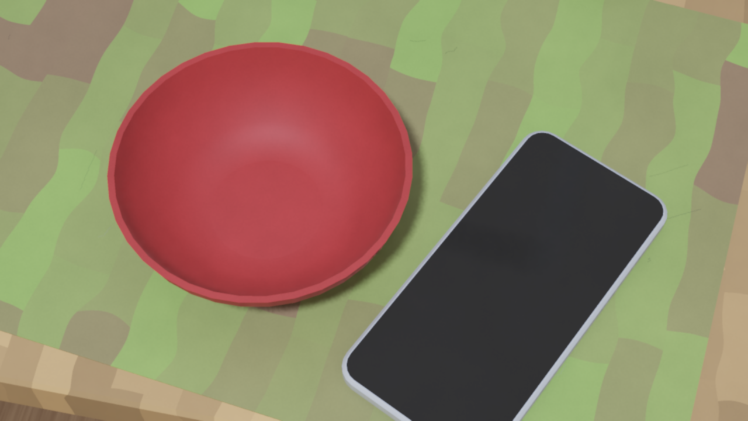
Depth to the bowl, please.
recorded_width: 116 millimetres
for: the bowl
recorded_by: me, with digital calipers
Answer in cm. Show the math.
Physical size = 11.6 cm (from the question)
Opposite edges: (107, 174), (412, 174)
Size in pixels = 412 - 107 = 305 px
Focal length ≈ 1280 px
Depth = focal length · physical size / size in pixels = 1280 · 11.6 / 305 = 48.7 cm
